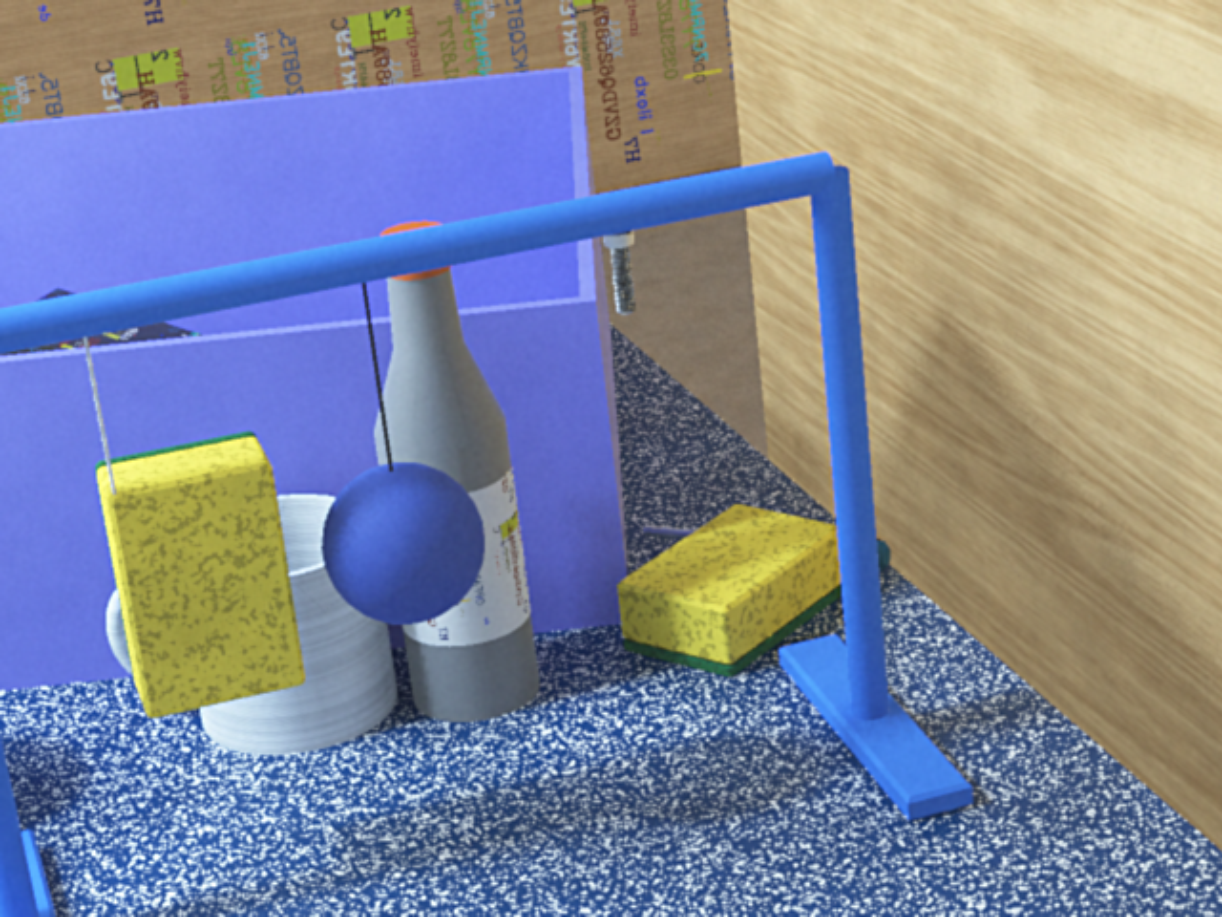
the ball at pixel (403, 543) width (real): 66 mm.
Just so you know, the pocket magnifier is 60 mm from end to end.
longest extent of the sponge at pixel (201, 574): 107 mm.
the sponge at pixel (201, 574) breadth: 68 mm.
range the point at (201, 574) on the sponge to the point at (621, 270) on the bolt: 210 mm.
